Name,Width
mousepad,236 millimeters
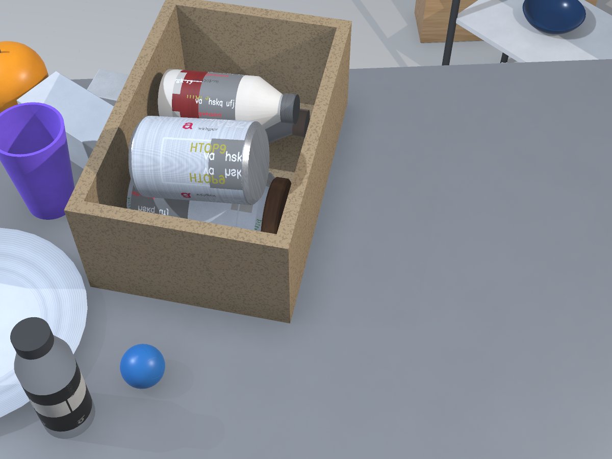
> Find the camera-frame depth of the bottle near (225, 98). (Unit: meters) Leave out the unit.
0.879
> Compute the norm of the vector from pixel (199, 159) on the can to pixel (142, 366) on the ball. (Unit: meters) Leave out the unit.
0.186
